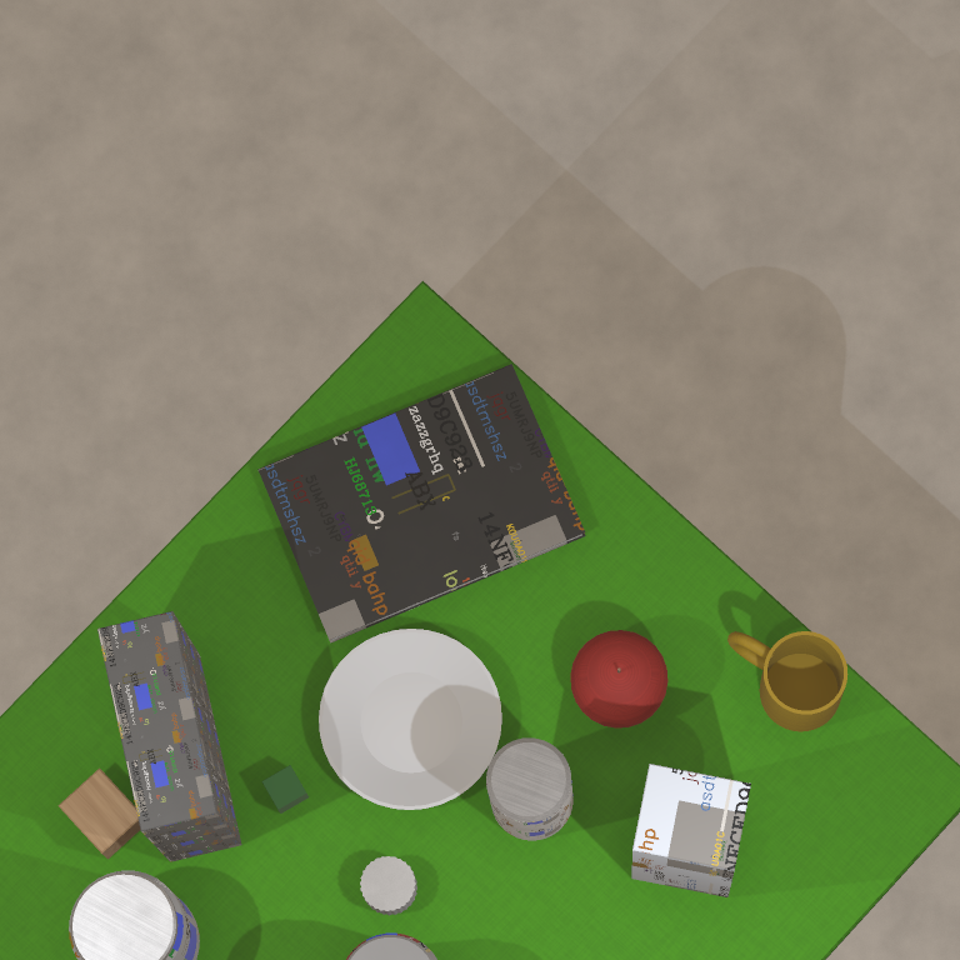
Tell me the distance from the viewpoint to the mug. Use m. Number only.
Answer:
3.1
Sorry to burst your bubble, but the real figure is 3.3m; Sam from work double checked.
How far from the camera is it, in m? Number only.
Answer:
3.3
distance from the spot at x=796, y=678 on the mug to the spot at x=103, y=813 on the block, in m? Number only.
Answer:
0.6
